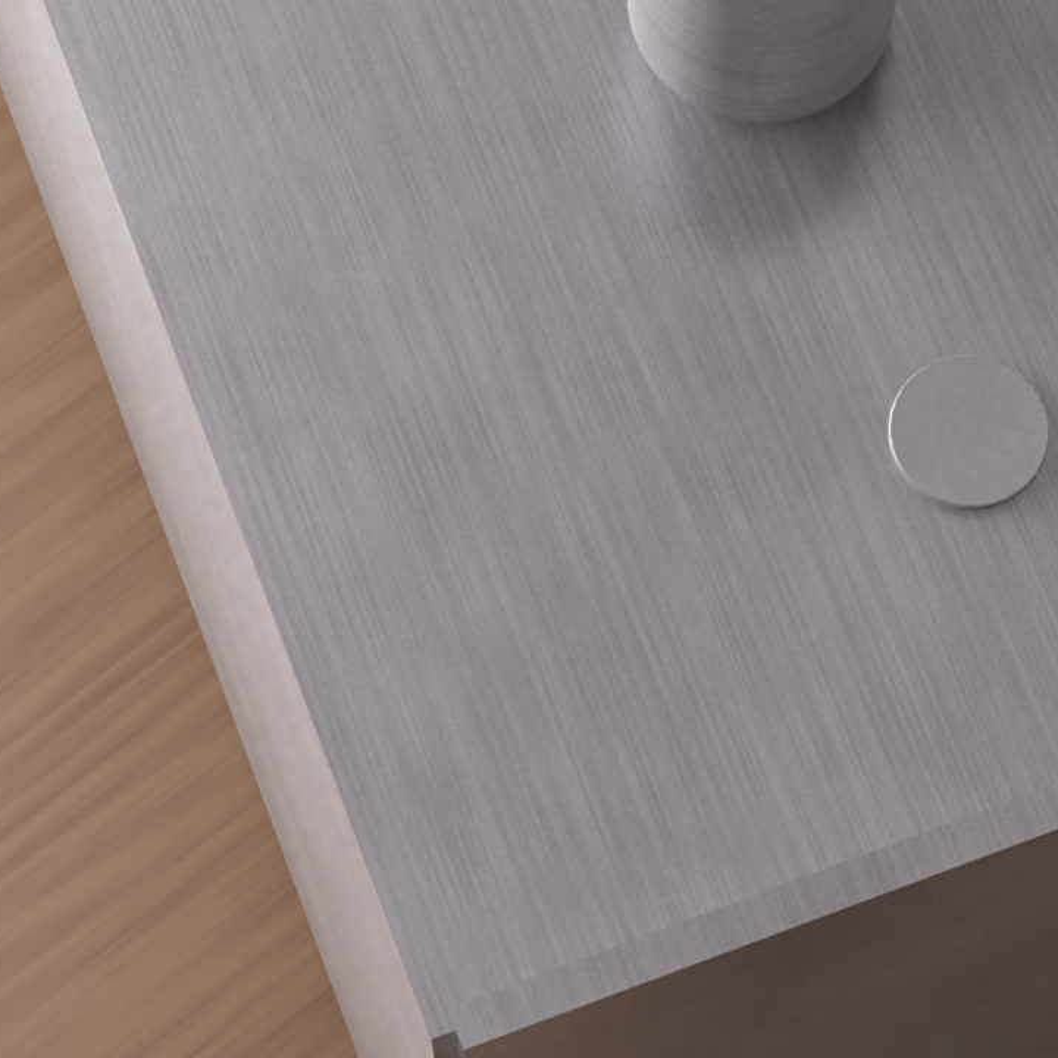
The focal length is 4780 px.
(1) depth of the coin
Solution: 65.7 centimeters
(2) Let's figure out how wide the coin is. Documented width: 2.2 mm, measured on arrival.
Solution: Roughly 2.2 centimeters. The 2.2 mm figure must have the wrong number or unit.
